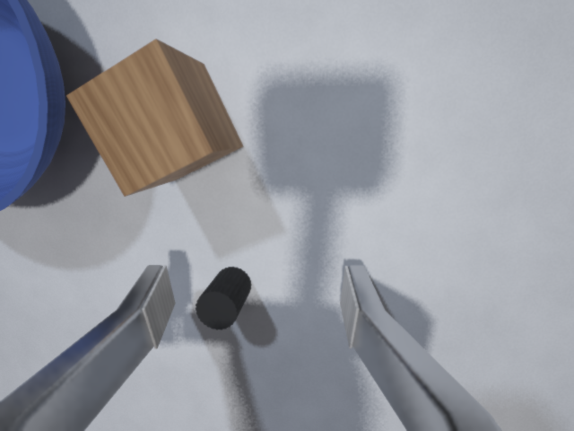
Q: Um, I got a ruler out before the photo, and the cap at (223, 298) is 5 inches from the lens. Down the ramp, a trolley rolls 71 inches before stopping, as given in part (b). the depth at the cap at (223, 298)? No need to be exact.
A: Depth: 5 inches.
